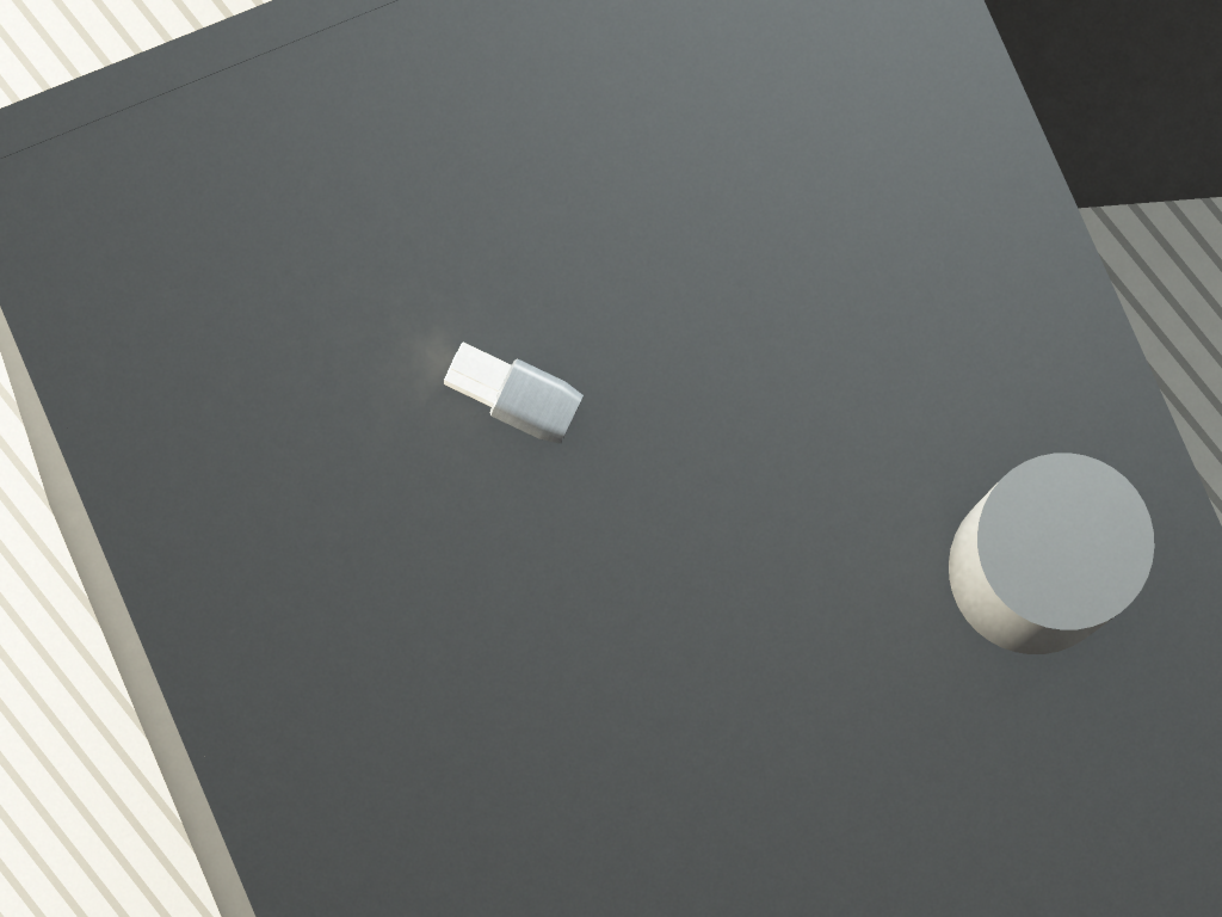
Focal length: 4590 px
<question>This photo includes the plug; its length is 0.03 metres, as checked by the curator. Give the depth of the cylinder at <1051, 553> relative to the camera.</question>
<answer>1.01 metres</answer>
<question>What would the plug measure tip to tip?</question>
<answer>0.03 metres</answer>
